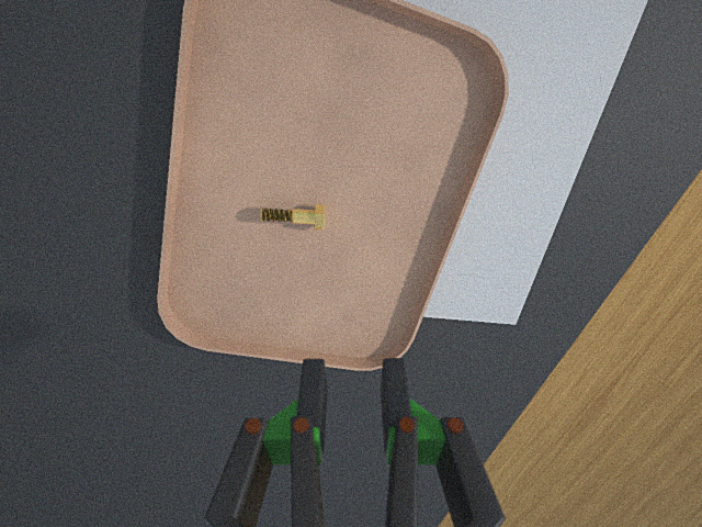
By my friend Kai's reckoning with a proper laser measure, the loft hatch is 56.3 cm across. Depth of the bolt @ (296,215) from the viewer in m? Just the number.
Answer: 0.237
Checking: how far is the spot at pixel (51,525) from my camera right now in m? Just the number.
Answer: 0.339
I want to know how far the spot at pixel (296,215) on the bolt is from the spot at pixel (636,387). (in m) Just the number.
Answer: 2.217
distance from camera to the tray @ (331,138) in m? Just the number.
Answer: 0.233
